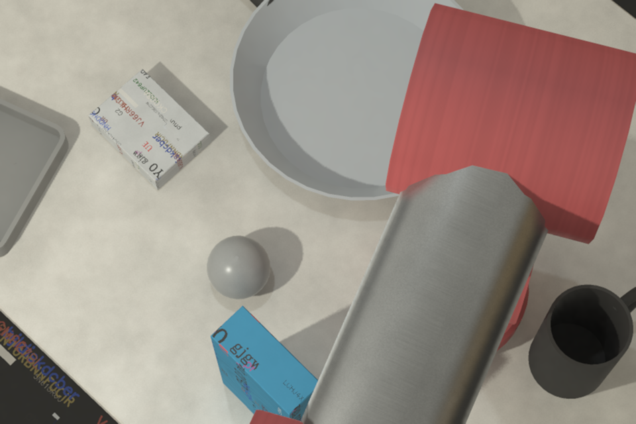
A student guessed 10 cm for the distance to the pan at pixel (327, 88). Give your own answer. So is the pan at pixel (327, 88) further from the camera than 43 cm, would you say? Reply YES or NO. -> YES.
